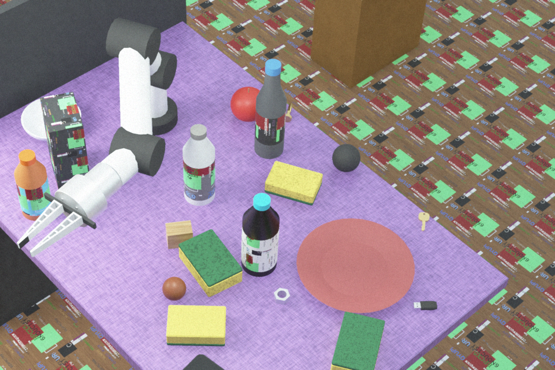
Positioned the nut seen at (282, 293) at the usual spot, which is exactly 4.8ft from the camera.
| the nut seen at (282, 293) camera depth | 4.8ft |
